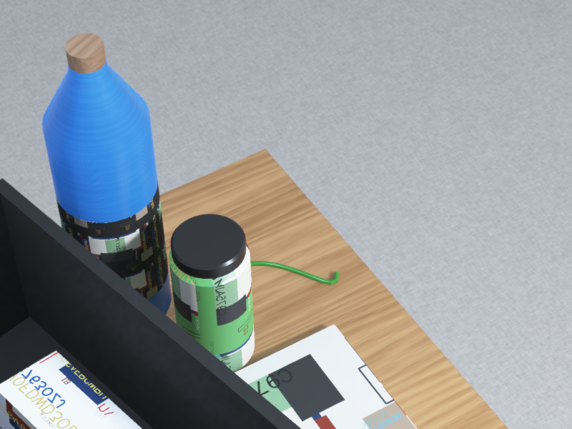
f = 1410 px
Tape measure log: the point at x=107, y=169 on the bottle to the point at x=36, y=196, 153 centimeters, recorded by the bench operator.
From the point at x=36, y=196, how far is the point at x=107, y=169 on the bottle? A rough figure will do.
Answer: 153 centimeters
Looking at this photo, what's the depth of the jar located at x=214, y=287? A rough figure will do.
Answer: 111 centimeters
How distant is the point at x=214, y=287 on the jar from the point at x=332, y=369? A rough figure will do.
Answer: 15 centimeters
